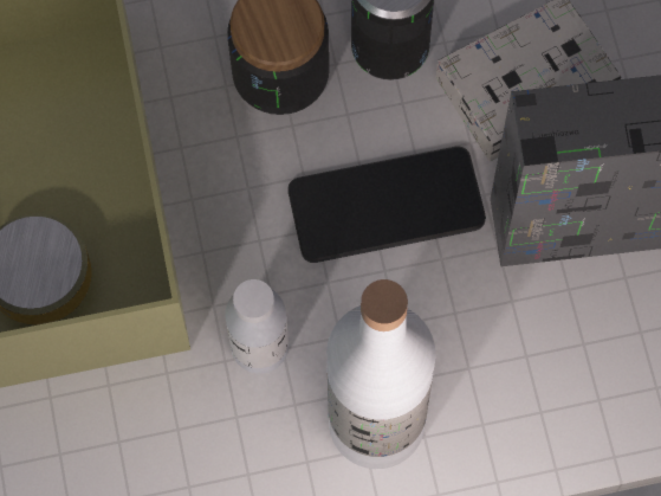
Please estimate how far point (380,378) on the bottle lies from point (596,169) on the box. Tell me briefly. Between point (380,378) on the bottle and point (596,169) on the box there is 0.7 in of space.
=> About 0.7 feet, going by the photo. Is 0.7 in a typo?
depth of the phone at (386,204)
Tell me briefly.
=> About 5.2 feet.
